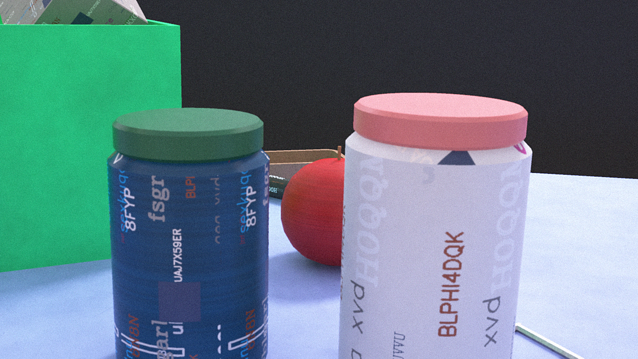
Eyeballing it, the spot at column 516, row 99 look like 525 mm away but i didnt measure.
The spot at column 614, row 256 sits 585 mm from the camera.
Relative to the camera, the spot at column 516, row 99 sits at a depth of 1001 mm.
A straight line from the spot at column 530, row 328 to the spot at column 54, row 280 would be 316 mm long.
